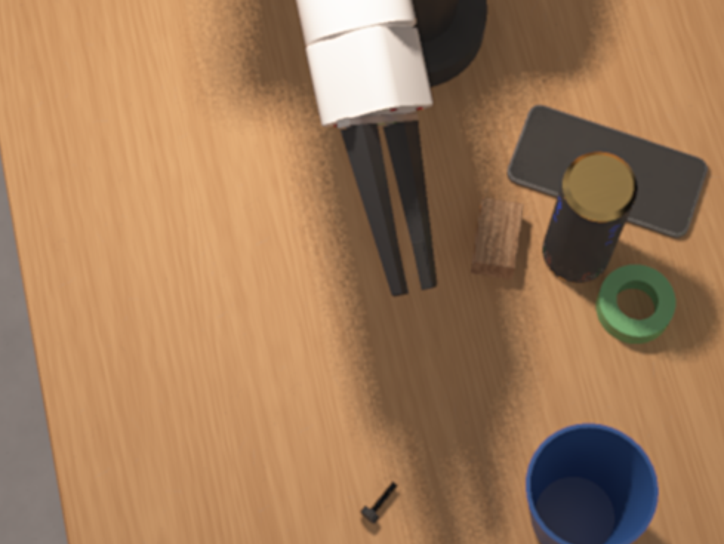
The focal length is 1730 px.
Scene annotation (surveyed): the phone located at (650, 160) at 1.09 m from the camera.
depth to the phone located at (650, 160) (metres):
1.09
